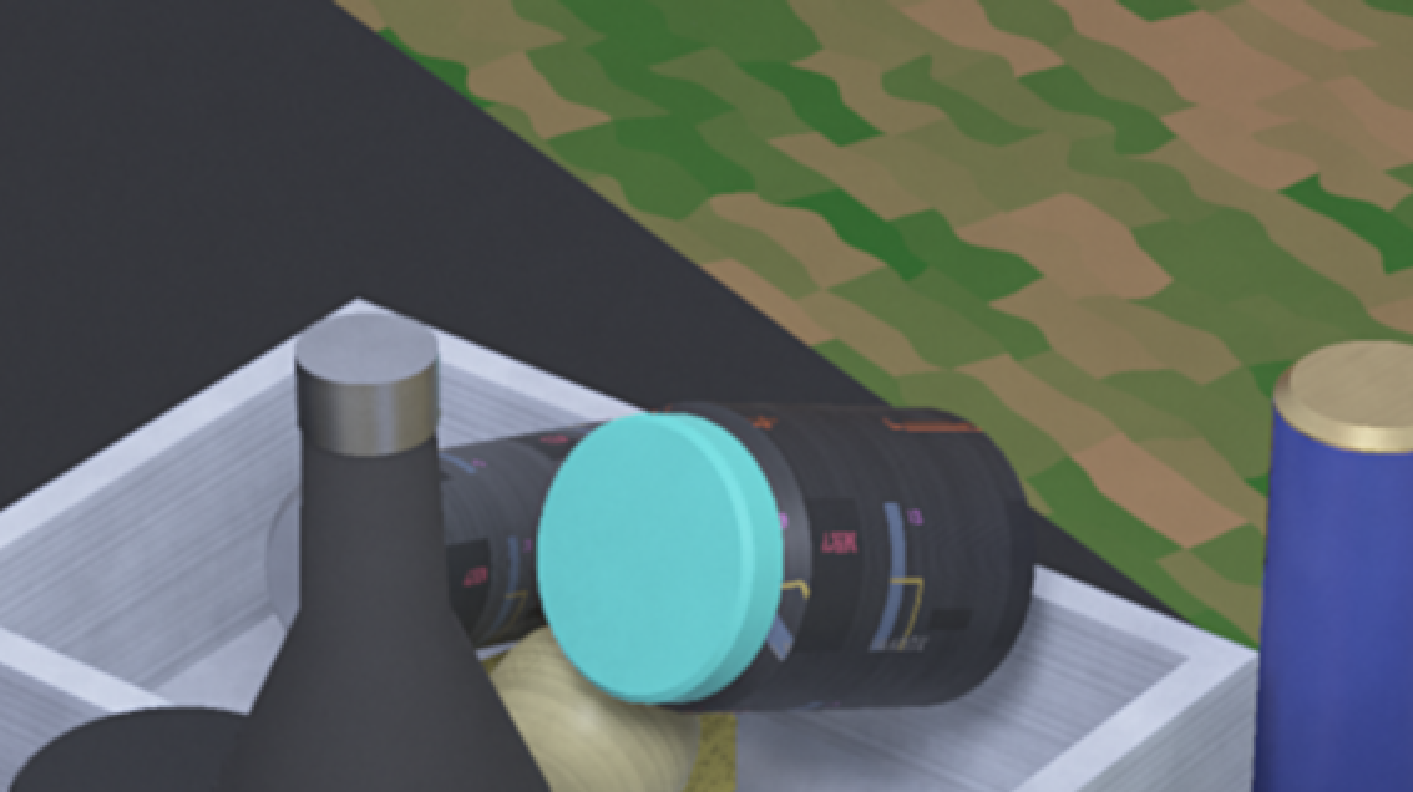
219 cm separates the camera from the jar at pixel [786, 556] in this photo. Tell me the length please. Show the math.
Depth = 219.0 cm, as given
Endpoints: (539, 559), (1035, 559)
Apparent span = 1035 - 539 = 496 px
Focal length ≈ 6760 px
True span = depth * apparent span / focal length = 219.0 * 496 / 6760 = 16.1 cm
